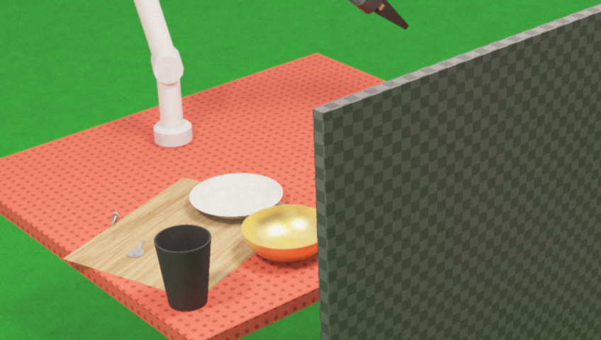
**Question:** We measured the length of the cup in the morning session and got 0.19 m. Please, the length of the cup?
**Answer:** 0.19 m

